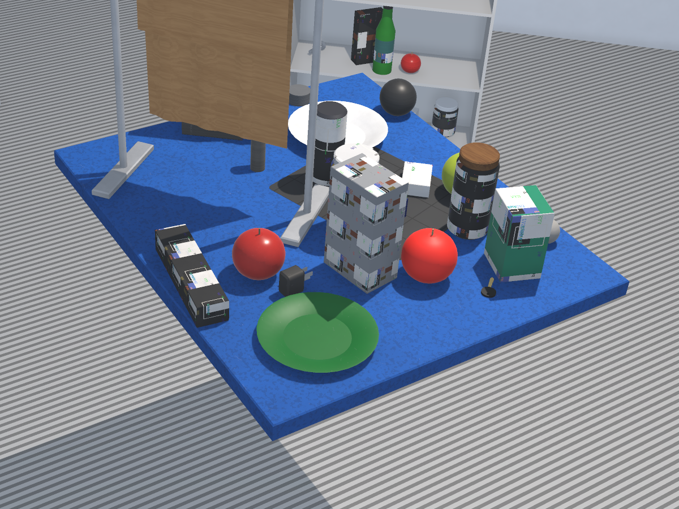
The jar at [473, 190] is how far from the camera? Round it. I'd estimate 1.7 m.
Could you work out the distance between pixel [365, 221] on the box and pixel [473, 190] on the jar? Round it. Somewhere around 0.2 m.
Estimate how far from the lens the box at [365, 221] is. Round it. The depth is 1.6 m.
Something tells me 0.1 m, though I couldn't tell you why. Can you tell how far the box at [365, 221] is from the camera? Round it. The camera is 1.6 m from the box at [365, 221].
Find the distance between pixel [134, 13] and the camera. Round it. Roughly 4.4 m from the viewpoint.
